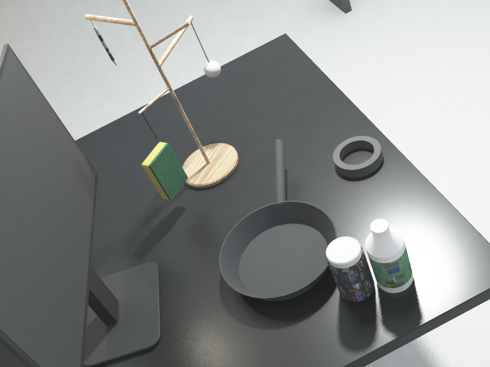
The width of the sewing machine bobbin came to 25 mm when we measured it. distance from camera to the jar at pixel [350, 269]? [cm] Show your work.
Physical size ≈ 6.3 cm
Edges: (332, 275), (367, 263)
Size in the image = sqrt((367 - 332)^2 + (275 - 263)^2) = 37 px
Focal length ≈ 640 px
Distance from the camera = focal length * physical size / size in the image = 640 * 6.3 / 37 = 109.0 cm
